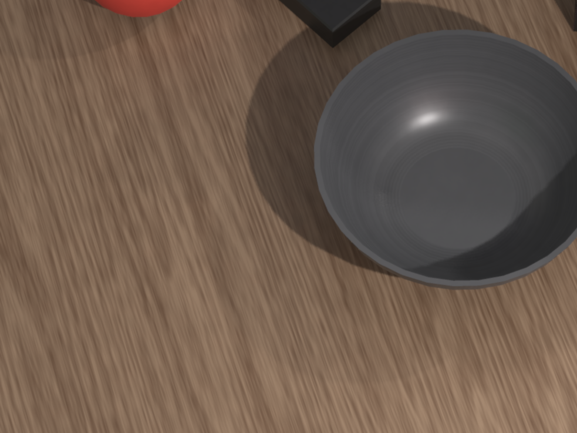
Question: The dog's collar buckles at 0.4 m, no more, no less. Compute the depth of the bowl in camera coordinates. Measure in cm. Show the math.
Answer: True size ≈ 14.8 cm
Endpoints: (350, 241), (570, 76)
Apparent size = √((570 − 350)² + (241 − 76)²) = 275 px
Focal length ≈ 2440 px
Distance = focal length × true size ÷ apparent size = 2440 × 14.8 ÷ 275 = 131.3 cm
